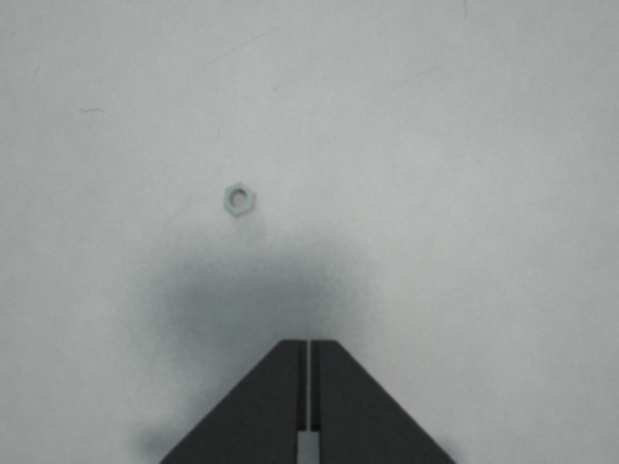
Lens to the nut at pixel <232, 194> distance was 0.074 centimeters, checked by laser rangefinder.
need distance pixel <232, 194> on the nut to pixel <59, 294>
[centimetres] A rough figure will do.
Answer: It comes to 8 centimeters.
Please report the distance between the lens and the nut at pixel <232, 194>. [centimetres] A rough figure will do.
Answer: I think there's been a mix-up: it looks like 12 centimeters, not 0.074 centimeters.
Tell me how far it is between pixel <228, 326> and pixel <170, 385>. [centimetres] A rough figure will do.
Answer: It comes to 3 centimeters.
